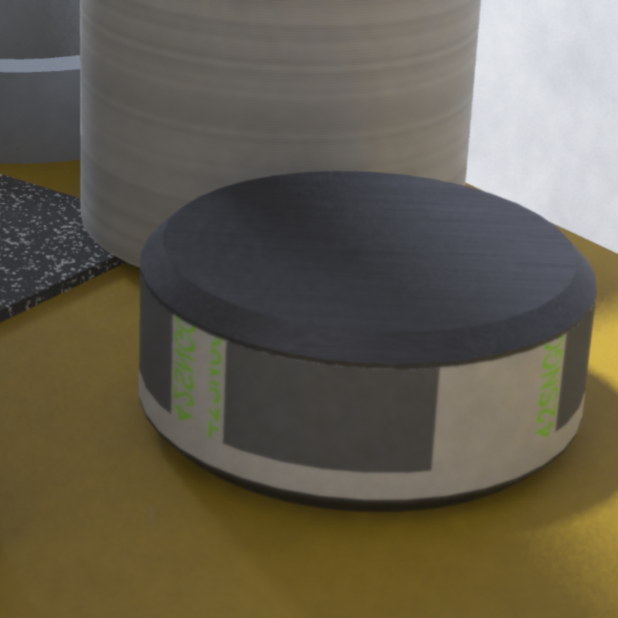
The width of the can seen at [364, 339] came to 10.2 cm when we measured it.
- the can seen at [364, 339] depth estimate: 39.1 cm
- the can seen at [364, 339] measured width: 10.2 cm
